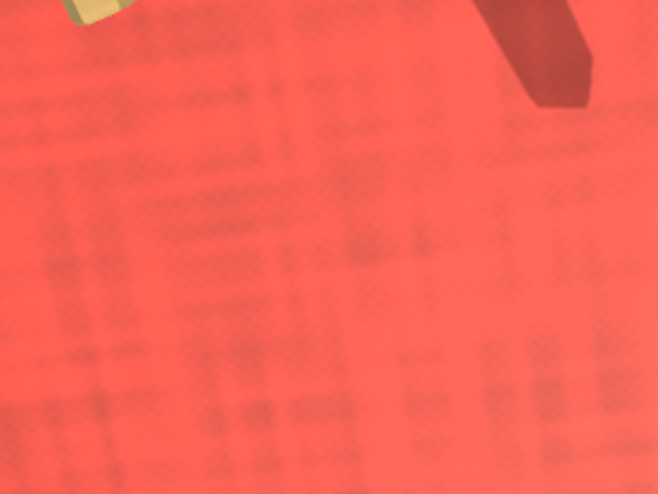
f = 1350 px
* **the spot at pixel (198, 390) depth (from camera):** 144 mm
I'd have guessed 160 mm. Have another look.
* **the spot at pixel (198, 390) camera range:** 144 mm
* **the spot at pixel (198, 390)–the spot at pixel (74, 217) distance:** 23 mm
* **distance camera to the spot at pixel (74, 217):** 137 mm
